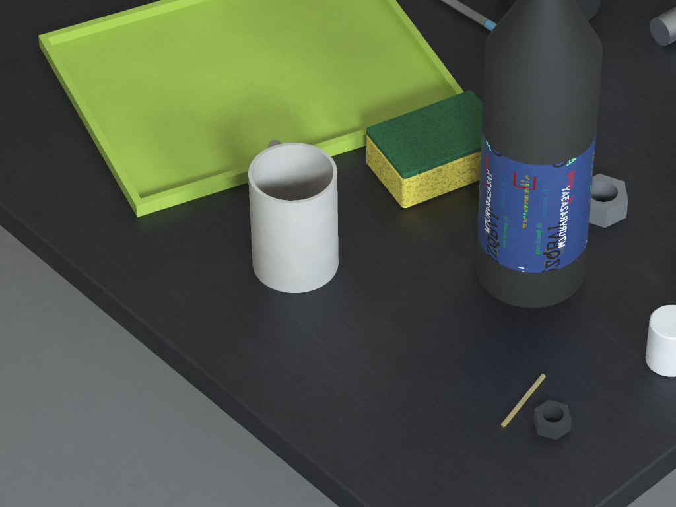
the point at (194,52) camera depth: 2.24m
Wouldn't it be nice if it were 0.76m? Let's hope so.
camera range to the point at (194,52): 2.24m
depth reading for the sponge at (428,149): 2.1m
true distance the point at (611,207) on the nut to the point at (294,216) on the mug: 0.28m
